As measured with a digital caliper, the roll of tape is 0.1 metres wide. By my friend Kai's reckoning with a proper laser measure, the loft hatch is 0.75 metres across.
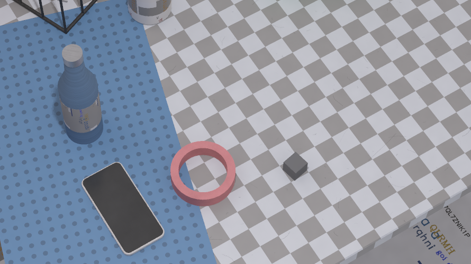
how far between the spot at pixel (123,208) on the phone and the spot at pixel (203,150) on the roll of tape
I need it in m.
0.16 metres
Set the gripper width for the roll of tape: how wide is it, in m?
0.1 metres
